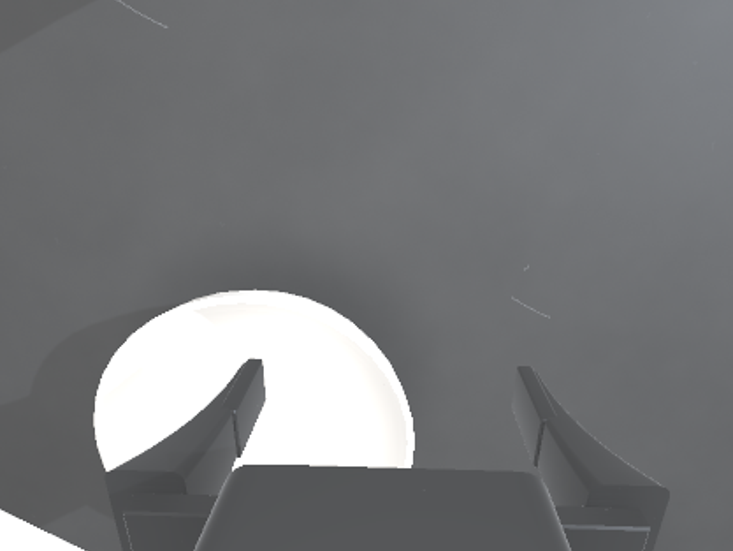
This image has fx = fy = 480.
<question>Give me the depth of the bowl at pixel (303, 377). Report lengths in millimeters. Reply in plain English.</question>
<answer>The camera sees the bowl at pixel (303, 377) at a depth of 262mm.</answer>
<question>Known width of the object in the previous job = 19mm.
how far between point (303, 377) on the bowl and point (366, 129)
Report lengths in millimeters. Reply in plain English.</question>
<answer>The Euclidean distance from point (303, 377) on the bowl to point (366, 129) measures 134mm.</answer>
